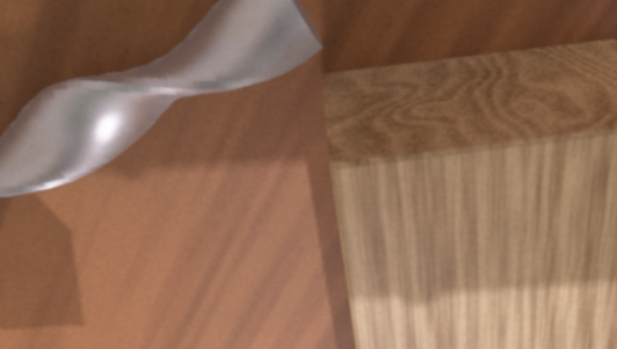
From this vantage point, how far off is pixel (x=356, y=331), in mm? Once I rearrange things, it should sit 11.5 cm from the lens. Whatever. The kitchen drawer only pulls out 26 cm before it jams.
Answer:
92 mm.
